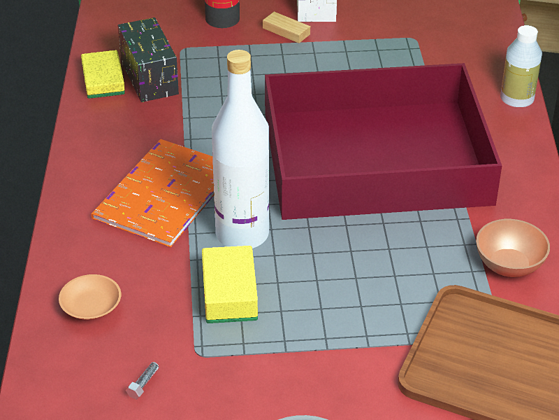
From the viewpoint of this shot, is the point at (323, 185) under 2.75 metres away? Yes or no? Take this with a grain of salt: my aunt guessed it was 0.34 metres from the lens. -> yes
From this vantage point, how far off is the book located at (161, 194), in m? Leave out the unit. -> 1.87
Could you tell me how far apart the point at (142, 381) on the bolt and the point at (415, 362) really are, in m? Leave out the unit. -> 0.35
